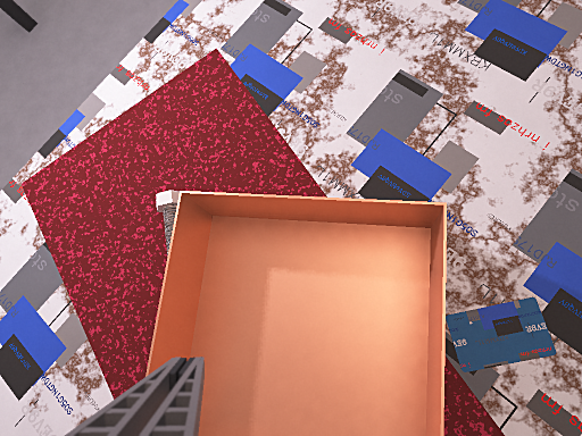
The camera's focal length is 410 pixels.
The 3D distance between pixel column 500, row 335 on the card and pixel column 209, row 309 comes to 29.4 cm.
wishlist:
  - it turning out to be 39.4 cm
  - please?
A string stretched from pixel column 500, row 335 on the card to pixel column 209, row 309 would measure 29.4 cm.
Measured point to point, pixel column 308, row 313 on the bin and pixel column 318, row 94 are 26 cm apart.
